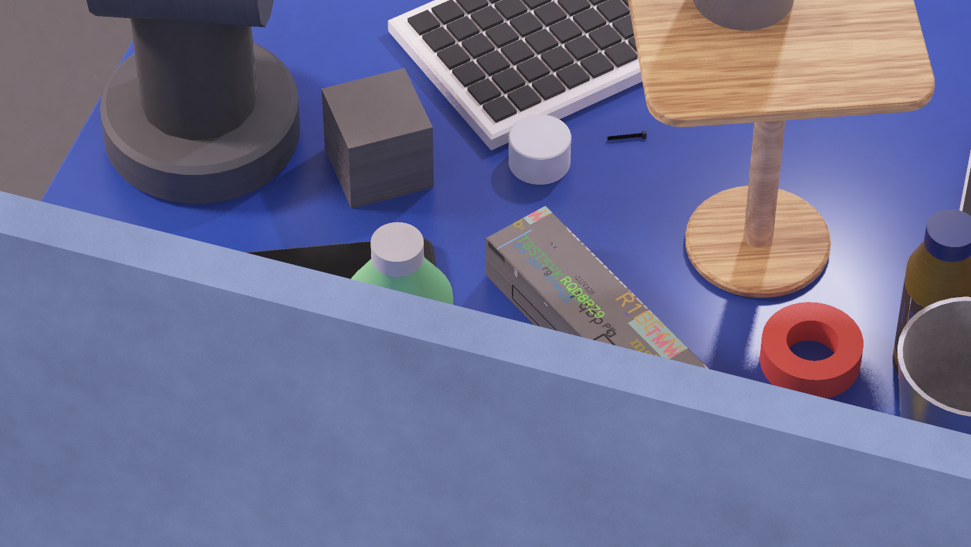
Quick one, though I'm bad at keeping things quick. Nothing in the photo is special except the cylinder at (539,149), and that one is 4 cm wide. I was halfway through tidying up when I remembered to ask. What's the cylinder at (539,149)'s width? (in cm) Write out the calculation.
True span = 4.0 cm (as stated)
There's nothing to calculate: the width is 4.0 cm.
